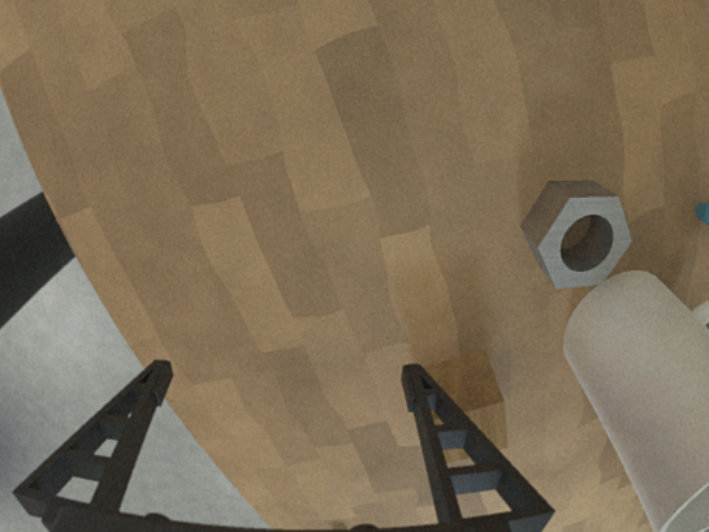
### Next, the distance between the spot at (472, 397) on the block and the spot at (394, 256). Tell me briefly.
The distance is about 0.07 meters.

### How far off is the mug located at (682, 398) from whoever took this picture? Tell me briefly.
I'd estimate 0.118 meters.

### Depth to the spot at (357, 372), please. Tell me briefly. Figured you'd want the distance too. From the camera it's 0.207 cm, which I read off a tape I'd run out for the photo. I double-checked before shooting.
That 0.207 cm doesn't fit this picture. I'd estimate 0.207 meters.

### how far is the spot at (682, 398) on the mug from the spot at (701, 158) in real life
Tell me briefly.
Just about 0.114 meters.

